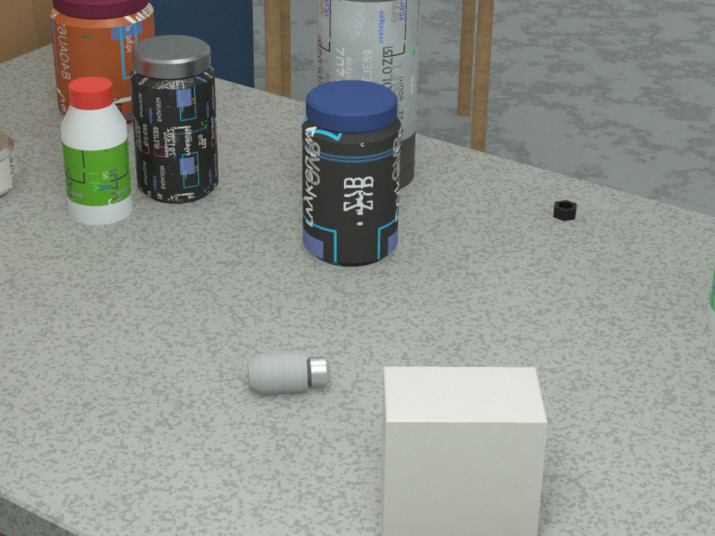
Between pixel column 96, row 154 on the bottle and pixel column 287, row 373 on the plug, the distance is 266 millimetres.
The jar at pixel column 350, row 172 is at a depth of 948 millimetres.
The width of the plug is 23 millimetres.
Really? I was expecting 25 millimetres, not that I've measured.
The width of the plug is 23 millimetres.
